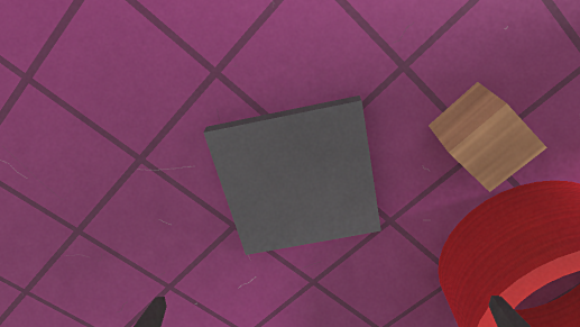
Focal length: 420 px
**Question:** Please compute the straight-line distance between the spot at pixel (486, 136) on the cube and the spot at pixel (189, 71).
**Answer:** 12.1 cm or so.

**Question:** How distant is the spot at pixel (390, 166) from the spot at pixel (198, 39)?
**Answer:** They're about 10.2 cm apart.

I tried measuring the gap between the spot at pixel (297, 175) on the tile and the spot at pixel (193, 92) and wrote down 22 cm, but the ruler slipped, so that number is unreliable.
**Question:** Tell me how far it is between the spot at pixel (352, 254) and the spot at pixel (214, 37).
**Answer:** Just about 12.8 cm.

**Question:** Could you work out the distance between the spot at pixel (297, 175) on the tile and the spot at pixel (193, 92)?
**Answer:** About 5.8 cm, straight-line.

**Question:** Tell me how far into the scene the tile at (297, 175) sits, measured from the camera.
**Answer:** Roughly 18.9 cm from the viewpoint.

